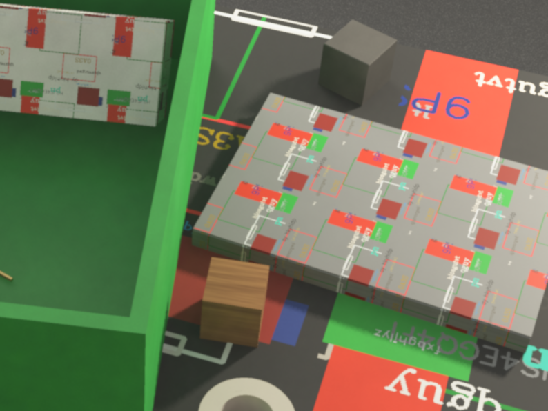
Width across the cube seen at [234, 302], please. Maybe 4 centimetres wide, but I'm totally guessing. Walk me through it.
Distance ≈ 78.5 cm
Edge pixels: (202, 296), (264, 306)
Size in pixels = √((264 − 202)² + (306 − 296)²) = 63 px
Focal length ≈ 1280 px
Physical size = distance × size in pixels ÷ focal length = 78.5 × 63 ÷ 1280 = 3.9 cm
